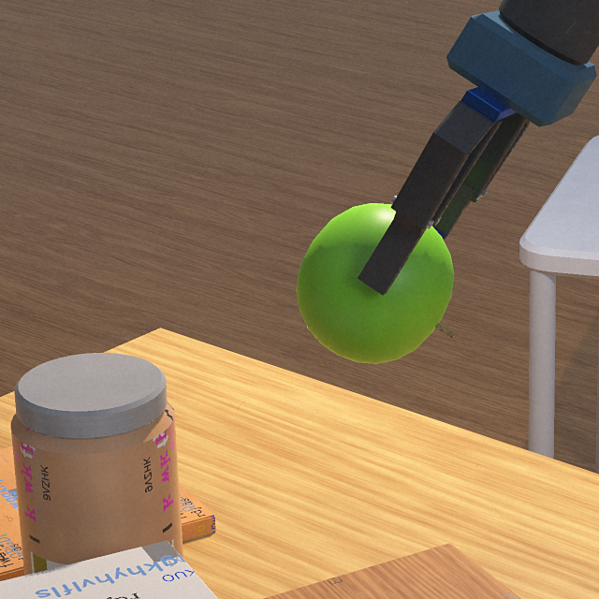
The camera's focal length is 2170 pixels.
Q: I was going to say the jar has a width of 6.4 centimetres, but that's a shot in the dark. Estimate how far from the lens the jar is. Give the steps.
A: Physical size ≈ 7.8 cm
Edge pixels: (15, 468), (176, 453)
Apparent size = √((176 - 15)² + (468 - 453)²) = 162 px
Depth = focal length × physical size / apparent size = 2170 × 7.8 / 162 = 104.5 cm
